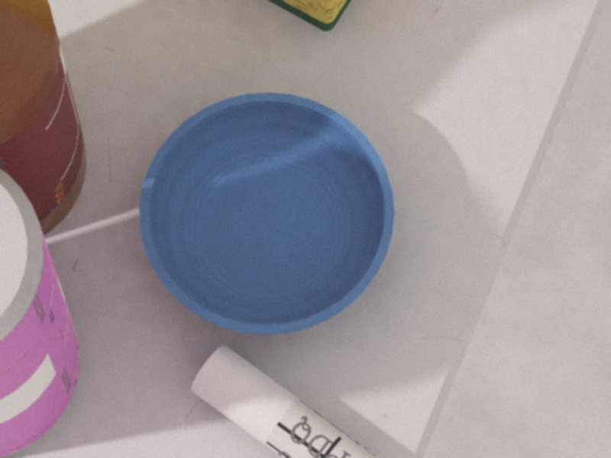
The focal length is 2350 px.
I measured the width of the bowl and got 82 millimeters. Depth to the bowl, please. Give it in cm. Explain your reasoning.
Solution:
Real span: about 8.2 cm (given)
Edges: (179, 300), (354, 125)
Span in the image = sqrt((354 - 179)^2 + (300 - 125)^2) = 247 px
Distance = focal length * real span / span in the image = 2350 * 8.2 / 247 = 78.0 cm
